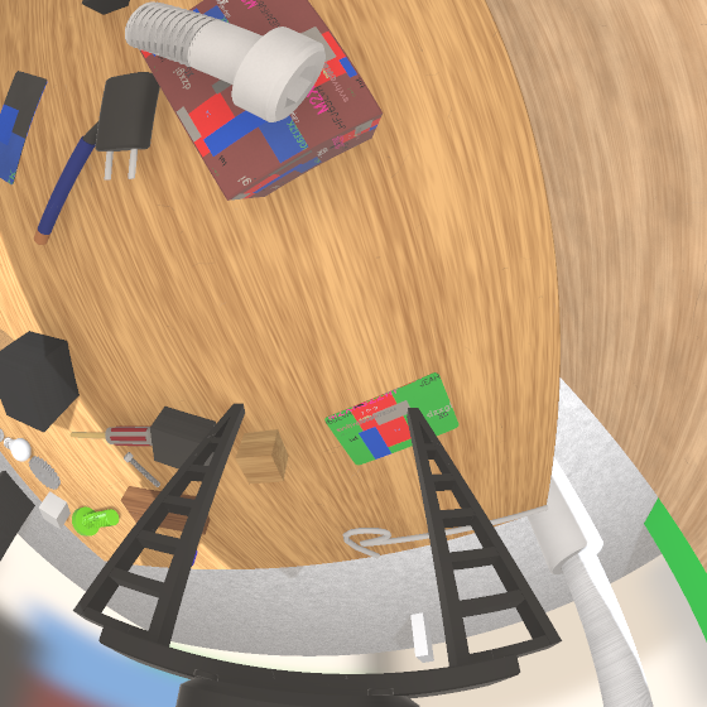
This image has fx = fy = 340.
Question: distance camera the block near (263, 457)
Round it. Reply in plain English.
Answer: Along the camera's viewing axis, the block near (263, 457) is 22 cm out.

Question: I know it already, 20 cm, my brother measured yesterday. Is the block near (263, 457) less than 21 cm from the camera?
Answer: yes

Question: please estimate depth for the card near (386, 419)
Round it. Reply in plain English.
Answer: The camera depth at the card near (386, 419) is 22 cm.

